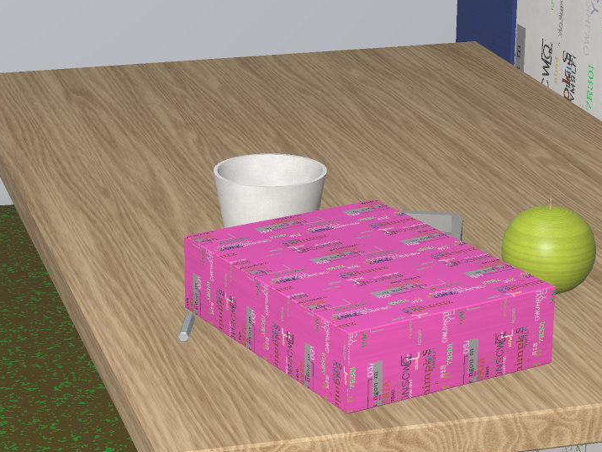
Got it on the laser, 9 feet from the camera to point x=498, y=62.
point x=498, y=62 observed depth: 9 feet
